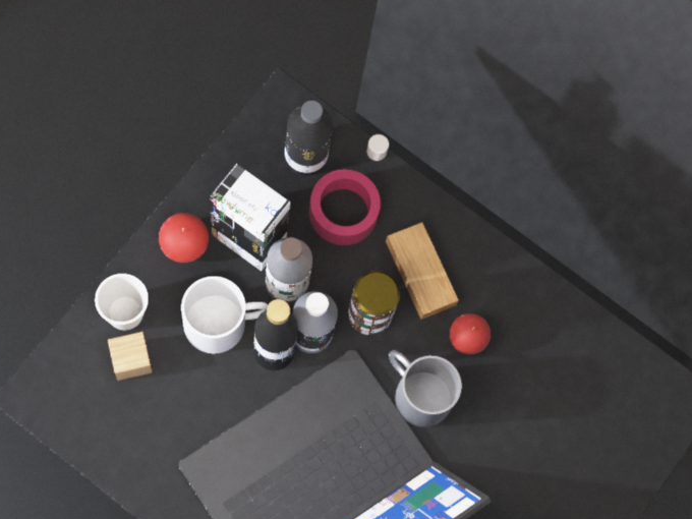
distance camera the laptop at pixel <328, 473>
~7.1 ft
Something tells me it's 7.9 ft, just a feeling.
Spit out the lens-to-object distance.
~7.1 ft
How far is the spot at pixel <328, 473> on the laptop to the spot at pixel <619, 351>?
~1.6 ft
